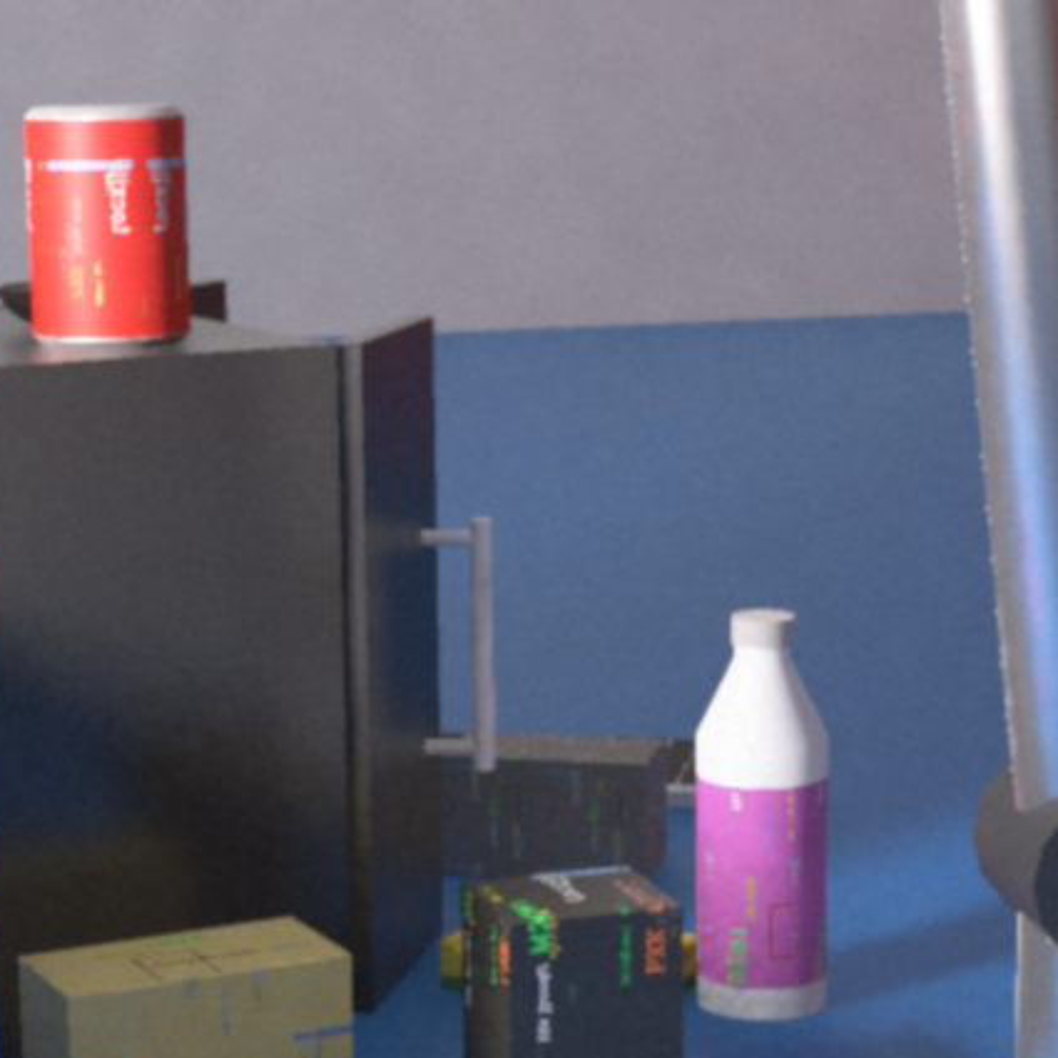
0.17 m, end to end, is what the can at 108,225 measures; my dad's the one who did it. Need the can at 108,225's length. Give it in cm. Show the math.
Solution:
True size ≈ 17.0 cm (your figure)
No estimate is needed, so the answer is 17.0 cm.
